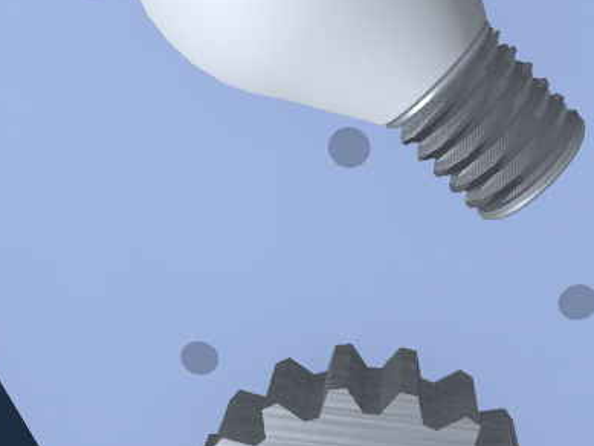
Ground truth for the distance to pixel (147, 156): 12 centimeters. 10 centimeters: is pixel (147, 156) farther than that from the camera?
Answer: Yes.
